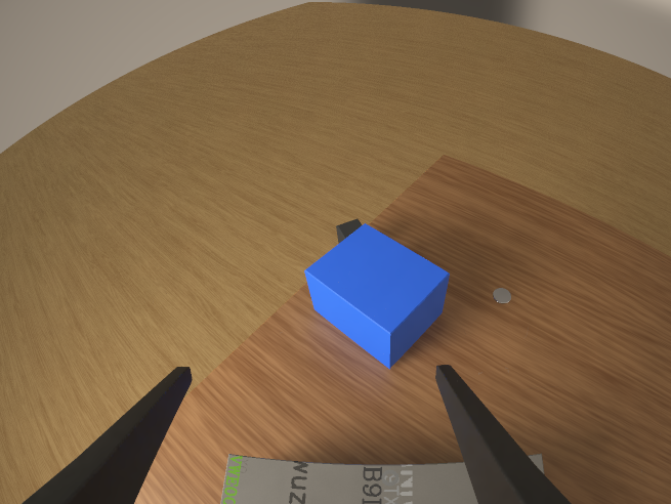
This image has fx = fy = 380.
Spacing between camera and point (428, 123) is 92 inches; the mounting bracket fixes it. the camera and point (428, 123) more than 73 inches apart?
Yes.
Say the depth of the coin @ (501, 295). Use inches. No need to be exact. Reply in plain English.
Measured from the camera, the coin @ (501, 295) is 16 inches away.
